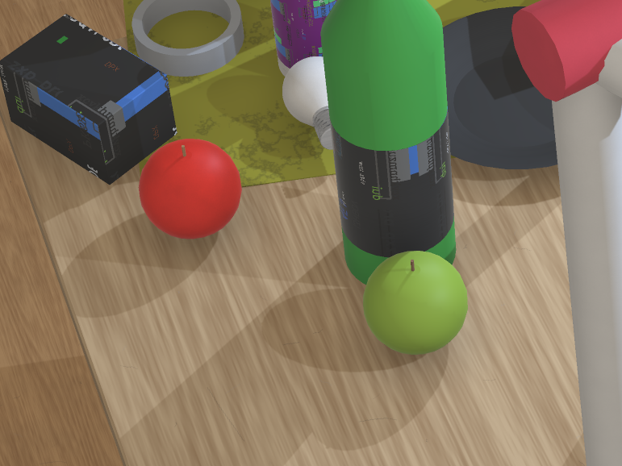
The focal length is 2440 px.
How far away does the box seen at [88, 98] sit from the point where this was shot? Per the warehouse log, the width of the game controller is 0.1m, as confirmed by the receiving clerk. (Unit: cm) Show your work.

Real span ~ 10.0 cm
Opposite edges: (54, 148), (120, 46)
Apparent span = sqrt((120 - 54)**2 + (148 - 46)**2) = 121 px
Depth = focal length * real span / apparent span = 2440 * 10.0 / 121 = 201.7 cm
